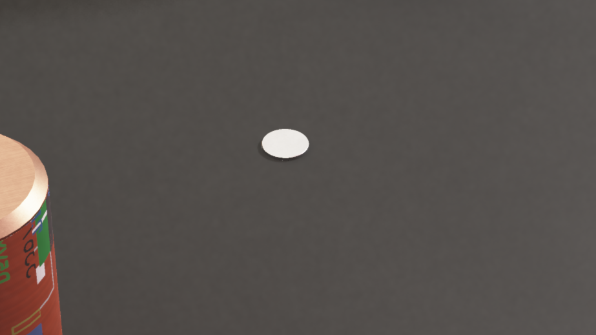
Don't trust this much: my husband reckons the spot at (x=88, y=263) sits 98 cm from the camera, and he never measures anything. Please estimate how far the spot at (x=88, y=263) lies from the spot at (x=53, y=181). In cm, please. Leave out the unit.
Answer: 5.8
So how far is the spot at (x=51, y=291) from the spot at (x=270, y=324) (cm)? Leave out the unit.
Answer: 12.8
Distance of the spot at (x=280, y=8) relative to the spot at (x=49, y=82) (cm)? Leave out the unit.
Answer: 12.6
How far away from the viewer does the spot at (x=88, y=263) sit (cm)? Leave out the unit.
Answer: 79
